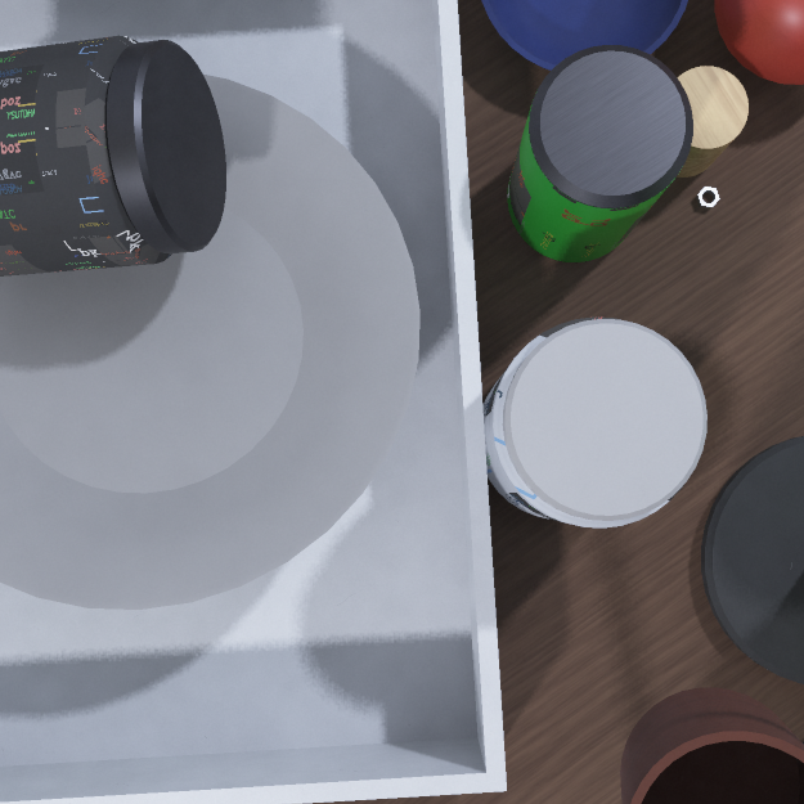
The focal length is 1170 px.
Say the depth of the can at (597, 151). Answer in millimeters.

466 mm

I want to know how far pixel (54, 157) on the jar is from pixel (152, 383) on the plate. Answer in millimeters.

122 mm

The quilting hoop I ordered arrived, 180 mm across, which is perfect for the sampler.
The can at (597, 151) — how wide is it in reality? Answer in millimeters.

63 mm

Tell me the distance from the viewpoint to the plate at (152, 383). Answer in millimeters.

528 mm

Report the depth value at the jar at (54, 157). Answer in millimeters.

436 mm

